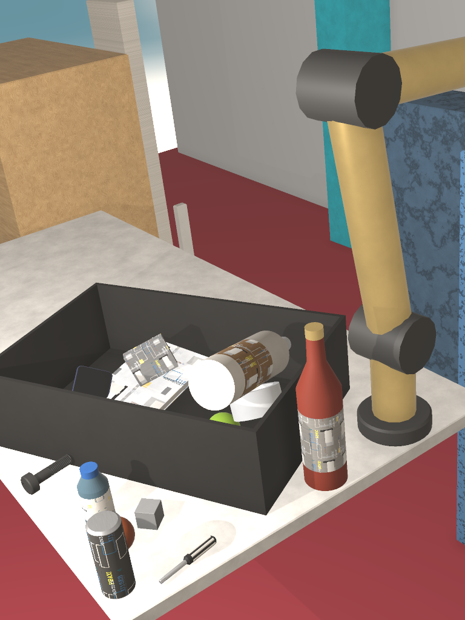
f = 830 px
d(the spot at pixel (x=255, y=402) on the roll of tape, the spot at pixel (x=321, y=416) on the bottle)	0.16 m.
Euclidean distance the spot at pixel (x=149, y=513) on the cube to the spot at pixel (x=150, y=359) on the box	0.39 m.
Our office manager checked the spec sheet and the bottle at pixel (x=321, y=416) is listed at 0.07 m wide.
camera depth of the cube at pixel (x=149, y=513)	1.29 m.
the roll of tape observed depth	1.39 m.
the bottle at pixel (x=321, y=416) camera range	1.27 m.
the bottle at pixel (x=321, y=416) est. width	0.07 m.
